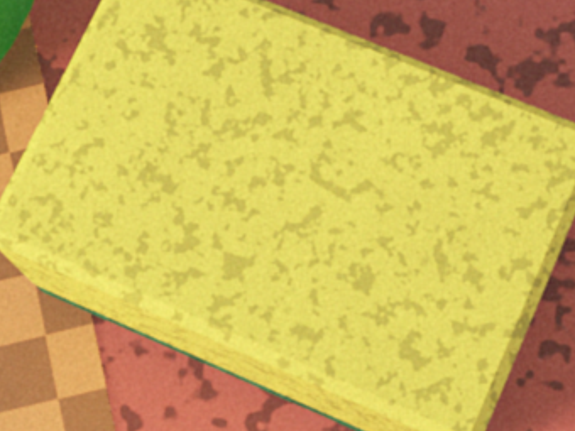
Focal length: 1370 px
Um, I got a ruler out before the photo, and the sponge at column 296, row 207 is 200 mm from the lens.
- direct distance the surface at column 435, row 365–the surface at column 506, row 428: 40 mm
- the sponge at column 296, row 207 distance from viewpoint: 200 mm
